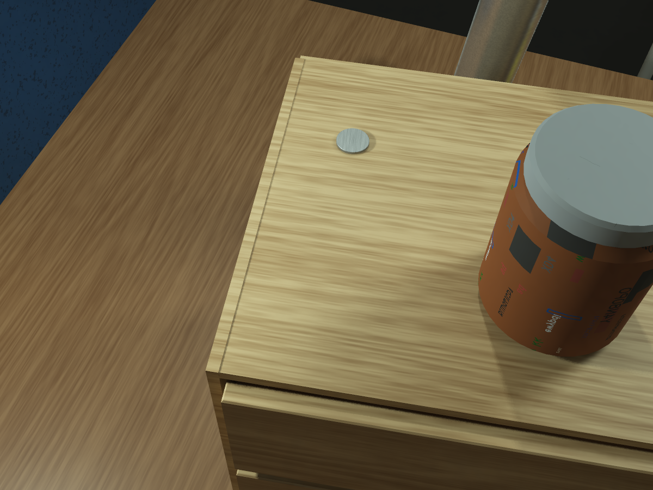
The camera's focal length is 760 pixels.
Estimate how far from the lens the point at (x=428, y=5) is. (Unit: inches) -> 89.4 inches
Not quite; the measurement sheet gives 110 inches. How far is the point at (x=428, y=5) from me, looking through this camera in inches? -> 110 inches
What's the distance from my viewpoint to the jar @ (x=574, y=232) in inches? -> 15.8 inches
